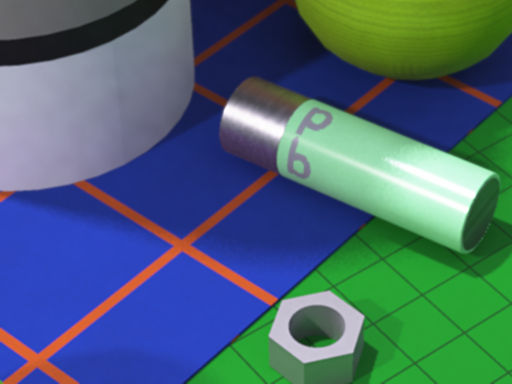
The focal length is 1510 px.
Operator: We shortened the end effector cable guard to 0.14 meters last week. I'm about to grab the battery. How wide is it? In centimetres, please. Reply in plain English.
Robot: Just about 2.1 cm.
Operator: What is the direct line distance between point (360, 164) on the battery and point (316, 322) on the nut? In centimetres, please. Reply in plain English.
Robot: Close to 4.2 cm.
